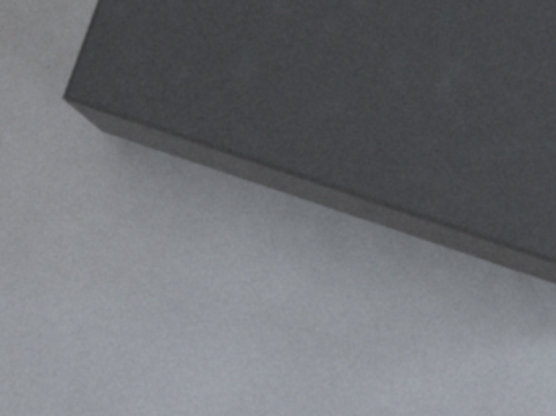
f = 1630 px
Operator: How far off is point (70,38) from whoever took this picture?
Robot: The distance from the camera to point (70,38) is 302mm.
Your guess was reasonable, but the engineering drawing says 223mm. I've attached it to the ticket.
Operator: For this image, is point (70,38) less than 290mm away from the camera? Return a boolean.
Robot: true
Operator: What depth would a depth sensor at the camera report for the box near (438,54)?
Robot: The depth of the box near (438,54) is 187mm.
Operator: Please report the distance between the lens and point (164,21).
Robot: The range from the camera to point (164,21) is 188mm.
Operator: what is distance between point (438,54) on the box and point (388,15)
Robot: A string stretched from point (438,54) on the box to point (388,15) would measure 7mm.
